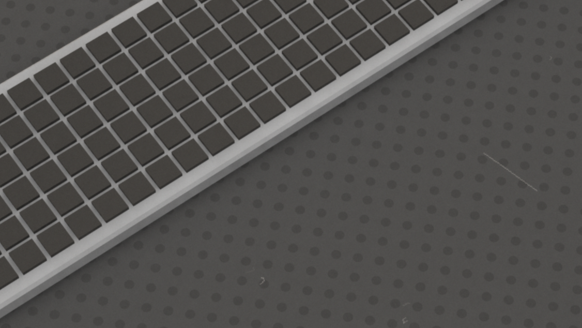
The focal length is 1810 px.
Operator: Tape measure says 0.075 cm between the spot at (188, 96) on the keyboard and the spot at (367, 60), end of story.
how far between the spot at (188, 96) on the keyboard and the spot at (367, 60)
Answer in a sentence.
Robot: It looks closer to 11.3 cm, so I'd double-check that 0.075 cm.
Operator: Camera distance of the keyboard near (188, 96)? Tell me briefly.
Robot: 110.2 cm or so.
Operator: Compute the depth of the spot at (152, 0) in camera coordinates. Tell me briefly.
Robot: Close to 114 cm.
